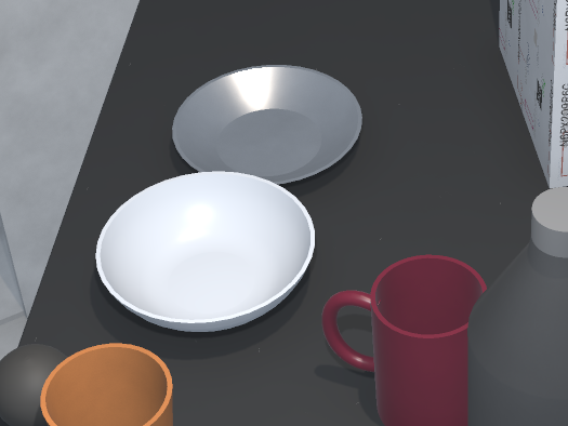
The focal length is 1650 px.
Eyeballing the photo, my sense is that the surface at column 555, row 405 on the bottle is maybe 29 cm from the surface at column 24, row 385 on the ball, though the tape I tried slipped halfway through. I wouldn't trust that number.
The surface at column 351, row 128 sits 125.3 cm from the camera.
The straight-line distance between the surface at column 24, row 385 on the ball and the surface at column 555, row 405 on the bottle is 39.9 cm.
